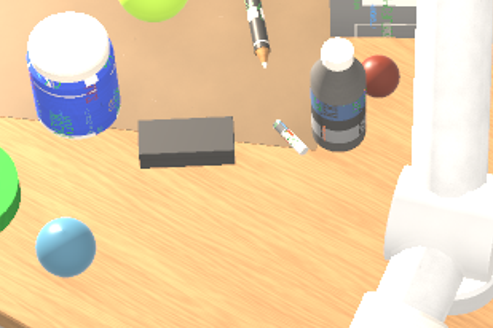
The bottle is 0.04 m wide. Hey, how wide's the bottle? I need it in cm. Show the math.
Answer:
Actual size = 4.0 cm, as given
No estimate is needed, so the answer is 4.0 cm.
